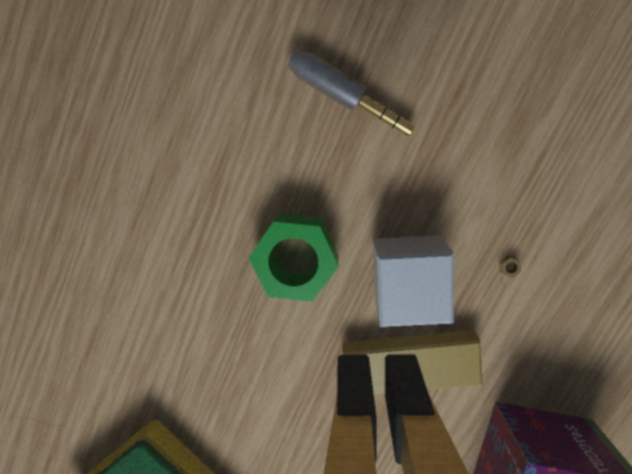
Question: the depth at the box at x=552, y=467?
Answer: Estimated at 216 millimetres.

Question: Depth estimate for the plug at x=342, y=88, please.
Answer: About 214 millimetres from the camera.

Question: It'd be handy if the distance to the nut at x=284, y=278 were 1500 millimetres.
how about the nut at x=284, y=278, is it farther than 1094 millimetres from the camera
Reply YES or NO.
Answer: NO.

